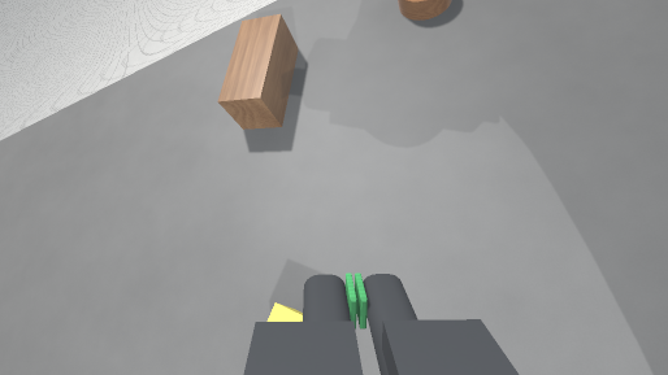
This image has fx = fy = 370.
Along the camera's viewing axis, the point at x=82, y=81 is 213.2 centimeters out.
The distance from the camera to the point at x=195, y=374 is 25.1 centimeters.
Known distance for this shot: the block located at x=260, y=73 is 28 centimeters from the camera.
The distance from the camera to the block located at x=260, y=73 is 28 centimeters.
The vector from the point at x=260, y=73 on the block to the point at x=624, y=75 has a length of 24.2 centimeters.
